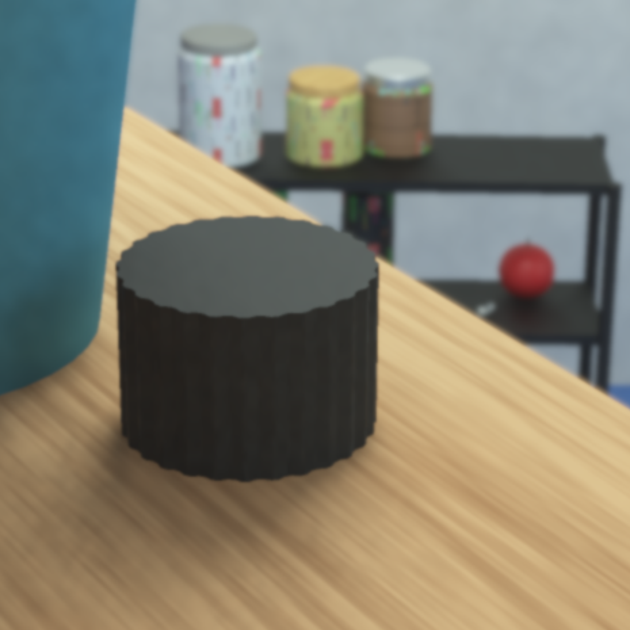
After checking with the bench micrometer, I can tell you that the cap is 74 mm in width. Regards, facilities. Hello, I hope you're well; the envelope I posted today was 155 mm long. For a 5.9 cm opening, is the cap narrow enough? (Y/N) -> N
